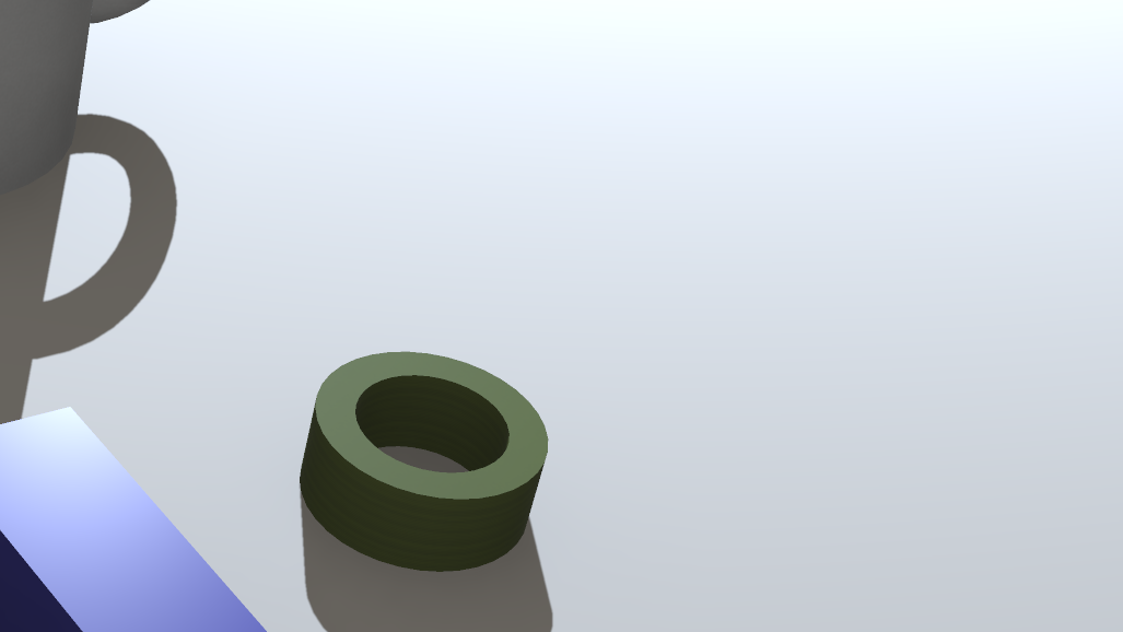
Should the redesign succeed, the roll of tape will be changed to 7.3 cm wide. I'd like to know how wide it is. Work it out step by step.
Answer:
Distance ~ 51.6 cm
Edge pixels: (309, 429), (535, 494)
Size in the image = sqrt((535 - 309)**2 + (494 - 429)**2) = 235 px
Focal length ~ 2570 px
Actual size = distance * size in the image / focal length = 51.6 * 235 / 2570 = 4.7 cm
